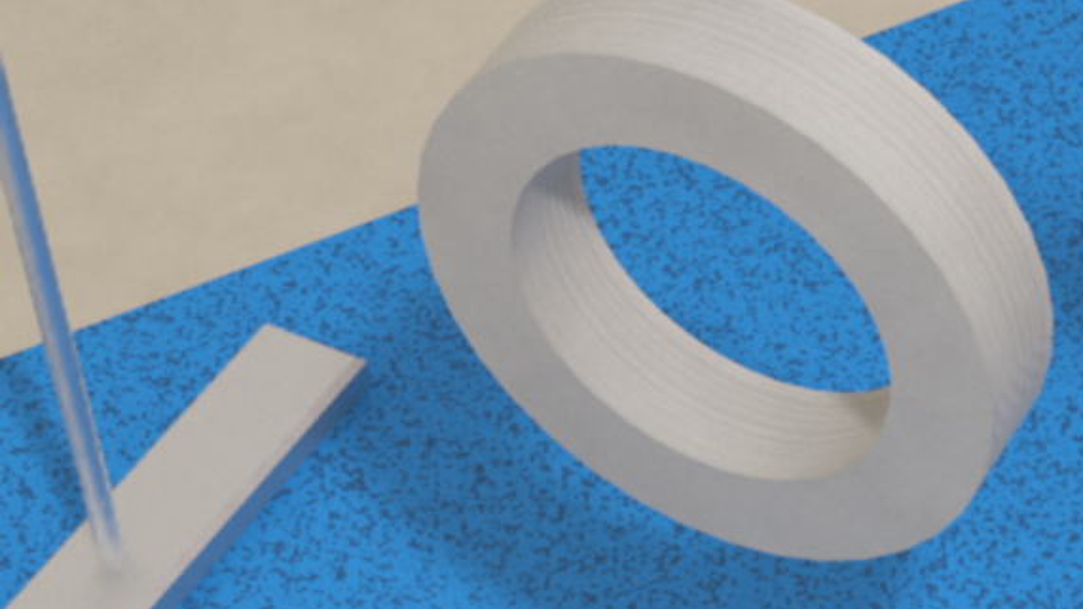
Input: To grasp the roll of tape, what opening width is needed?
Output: 11.1 centimeters
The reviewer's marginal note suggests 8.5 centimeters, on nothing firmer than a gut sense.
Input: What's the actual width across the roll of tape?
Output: 11.1 centimeters
